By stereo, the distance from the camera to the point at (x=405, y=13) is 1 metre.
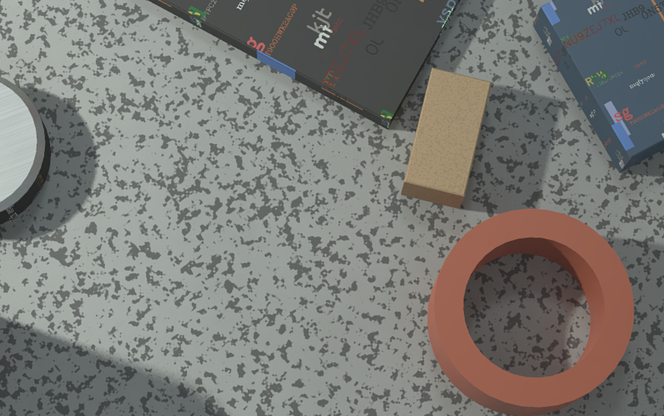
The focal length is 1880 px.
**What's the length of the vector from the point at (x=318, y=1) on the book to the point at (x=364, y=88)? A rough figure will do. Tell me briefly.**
0.05 metres

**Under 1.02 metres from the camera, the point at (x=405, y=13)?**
yes

